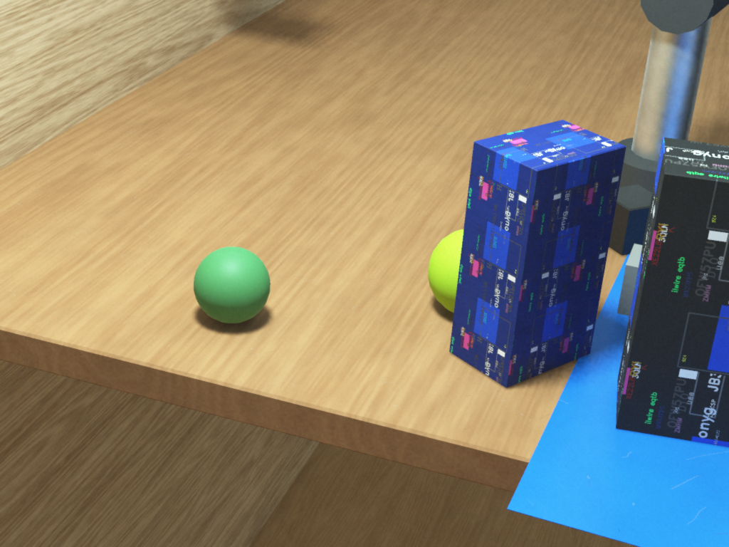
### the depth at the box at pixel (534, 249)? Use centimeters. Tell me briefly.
Approximately 87.2 centimeters.

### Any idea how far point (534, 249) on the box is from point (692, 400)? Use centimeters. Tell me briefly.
My estimate is 14.6 centimeters.

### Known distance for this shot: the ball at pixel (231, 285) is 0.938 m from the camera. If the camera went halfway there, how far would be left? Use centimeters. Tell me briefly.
Going by the figure you gave, it's 46.9 centimeters.

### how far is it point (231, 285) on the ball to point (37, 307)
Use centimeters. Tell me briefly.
I get 15.6 centimeters.

